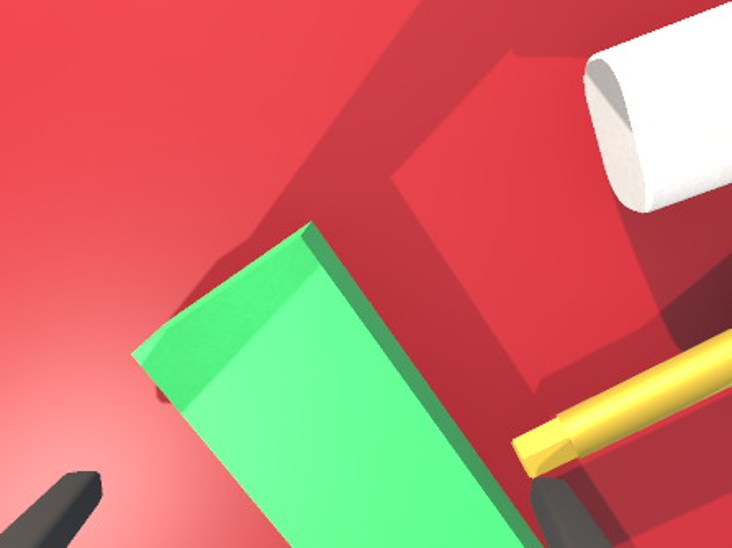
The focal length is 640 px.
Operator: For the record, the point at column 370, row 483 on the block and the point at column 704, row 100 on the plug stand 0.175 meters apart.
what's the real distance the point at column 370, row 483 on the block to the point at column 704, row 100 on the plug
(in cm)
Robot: 17.5 cm
